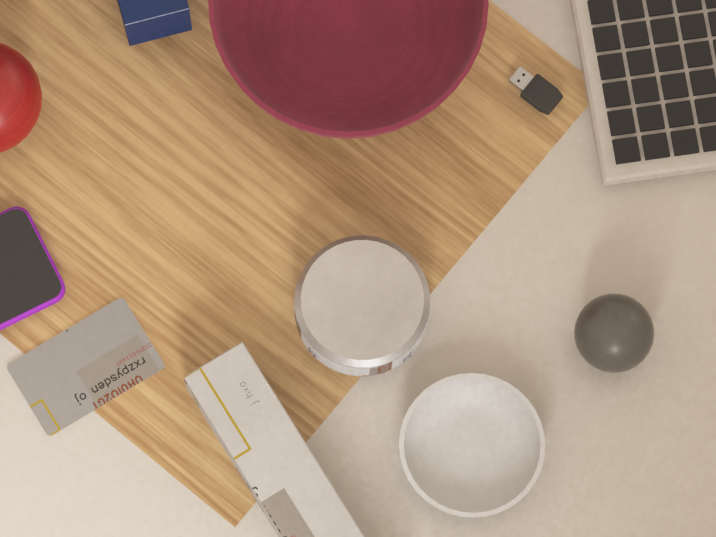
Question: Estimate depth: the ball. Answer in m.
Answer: approx. 1.65 m

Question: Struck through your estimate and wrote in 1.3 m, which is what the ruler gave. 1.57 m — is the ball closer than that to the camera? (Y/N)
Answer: Y

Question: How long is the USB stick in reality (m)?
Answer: approx. 0.03 m

